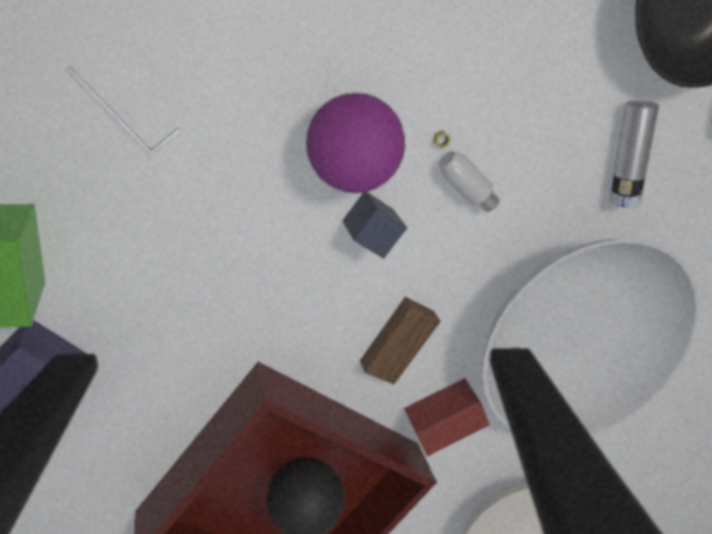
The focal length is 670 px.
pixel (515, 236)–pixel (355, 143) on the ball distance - 6.7 inches
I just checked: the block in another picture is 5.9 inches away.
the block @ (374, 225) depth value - 15.8 inches
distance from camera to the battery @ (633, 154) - 17.4 inches
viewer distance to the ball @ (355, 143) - 13.8 inches
